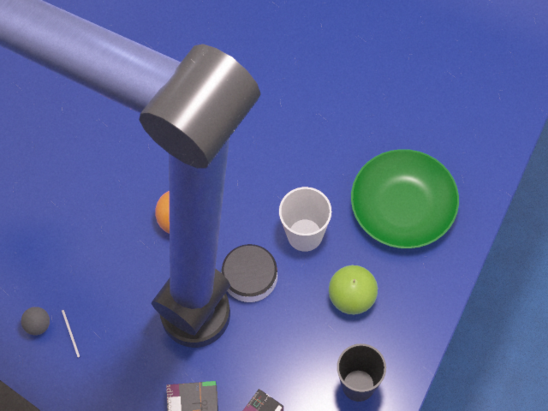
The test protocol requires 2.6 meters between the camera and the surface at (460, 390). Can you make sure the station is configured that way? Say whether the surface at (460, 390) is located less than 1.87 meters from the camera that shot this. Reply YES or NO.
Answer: NO
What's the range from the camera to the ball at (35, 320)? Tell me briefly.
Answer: About 1.89 meters.
